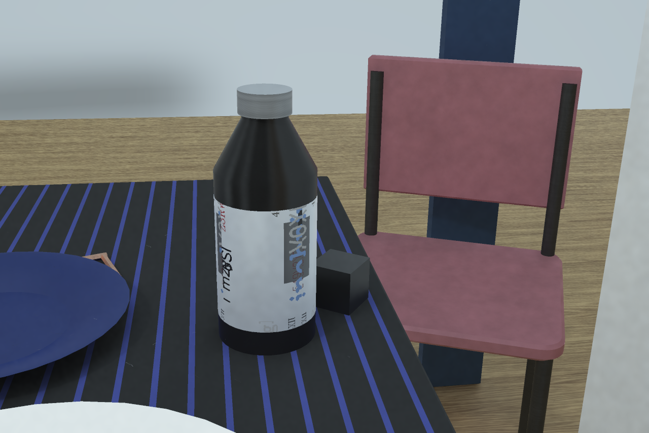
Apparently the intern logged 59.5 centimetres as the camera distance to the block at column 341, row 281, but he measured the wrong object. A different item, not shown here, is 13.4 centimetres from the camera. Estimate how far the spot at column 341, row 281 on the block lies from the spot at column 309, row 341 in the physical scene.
Approximately 4.7 centimetres.
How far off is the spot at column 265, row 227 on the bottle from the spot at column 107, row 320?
Straight line: 11.3 centimetres.
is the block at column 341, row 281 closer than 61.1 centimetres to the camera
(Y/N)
Y
